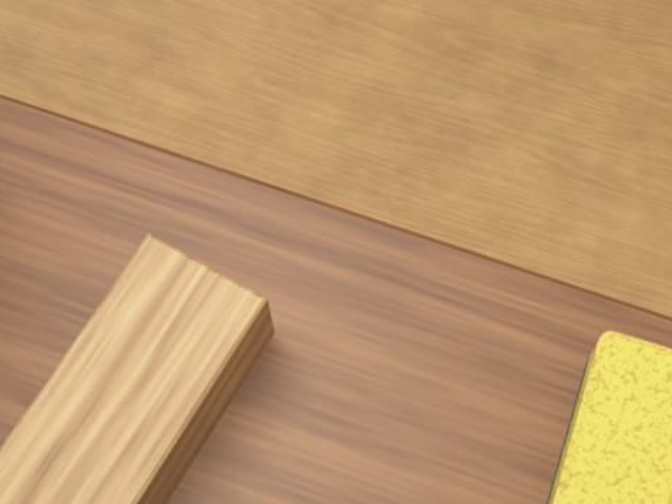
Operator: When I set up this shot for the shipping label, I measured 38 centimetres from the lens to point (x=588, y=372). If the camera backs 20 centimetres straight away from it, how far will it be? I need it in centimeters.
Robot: 58 centimetres
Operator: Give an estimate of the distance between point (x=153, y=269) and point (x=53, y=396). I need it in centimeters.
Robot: 4.5 centimetres
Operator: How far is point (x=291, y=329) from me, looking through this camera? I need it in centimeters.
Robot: 40.9 centimetres
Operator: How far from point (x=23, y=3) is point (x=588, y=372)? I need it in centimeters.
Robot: 99.1 centimetres
